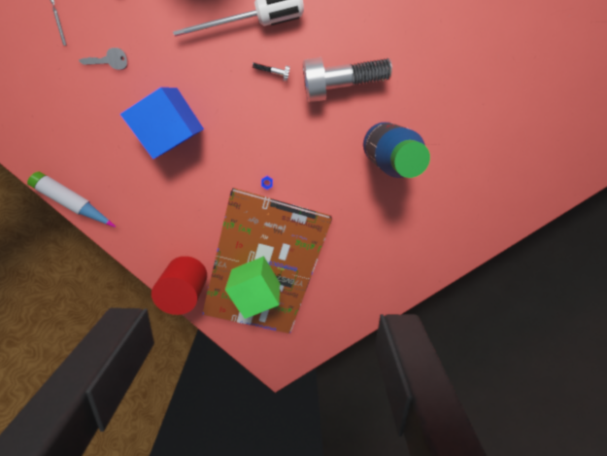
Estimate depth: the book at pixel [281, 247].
About 0.396 meters from the camera.

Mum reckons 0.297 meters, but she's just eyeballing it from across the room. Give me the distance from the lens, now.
I'd estimate 0.396 meters.

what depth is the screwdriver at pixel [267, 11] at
It's roughly 0.295 meters from the lens.

